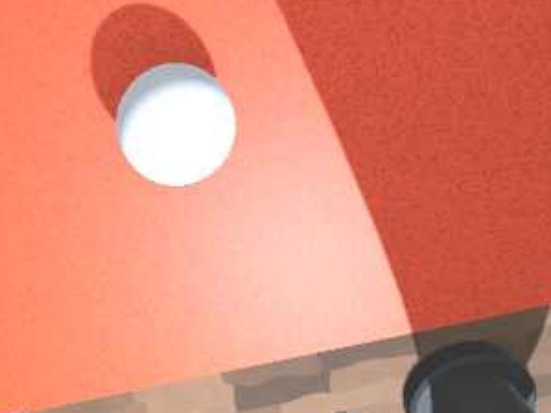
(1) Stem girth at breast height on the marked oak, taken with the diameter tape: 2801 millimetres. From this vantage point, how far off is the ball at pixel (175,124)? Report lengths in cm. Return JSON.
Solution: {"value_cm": 29}
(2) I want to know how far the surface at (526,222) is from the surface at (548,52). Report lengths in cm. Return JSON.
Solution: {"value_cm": 10.6}
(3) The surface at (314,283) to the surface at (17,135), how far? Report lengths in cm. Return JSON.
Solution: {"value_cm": 22}
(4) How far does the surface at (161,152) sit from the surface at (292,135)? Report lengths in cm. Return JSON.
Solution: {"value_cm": 10.2}
